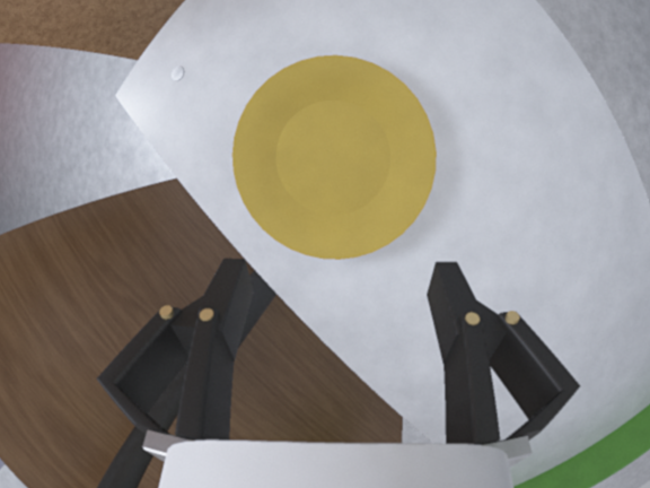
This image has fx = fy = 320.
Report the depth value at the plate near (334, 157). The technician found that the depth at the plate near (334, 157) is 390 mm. The depth is 390 mm.
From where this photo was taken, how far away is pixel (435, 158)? It's 347 mm away.
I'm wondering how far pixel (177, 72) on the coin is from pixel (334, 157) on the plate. It comes to 275 mm.
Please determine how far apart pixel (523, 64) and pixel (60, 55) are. Straight line: 2335 mm.
